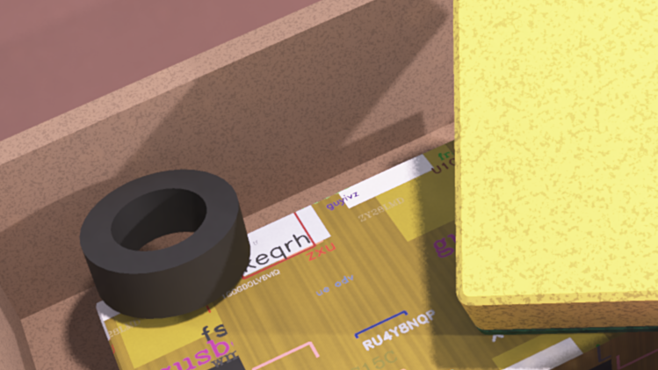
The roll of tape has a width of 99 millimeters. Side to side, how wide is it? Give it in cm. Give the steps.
Actual size ≈ 9.9 cm (as stated)
There's nothing to calculate: the width is 9.9 cm.
